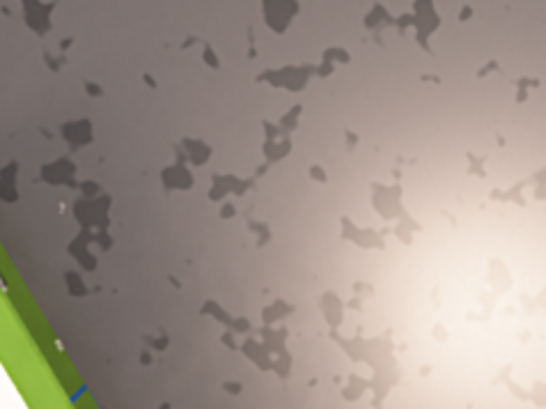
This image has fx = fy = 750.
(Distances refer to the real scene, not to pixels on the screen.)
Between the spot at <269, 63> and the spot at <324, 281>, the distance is 2 in.
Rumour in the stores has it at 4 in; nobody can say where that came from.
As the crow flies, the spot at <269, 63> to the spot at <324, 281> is 2 in.
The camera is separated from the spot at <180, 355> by 7 in.
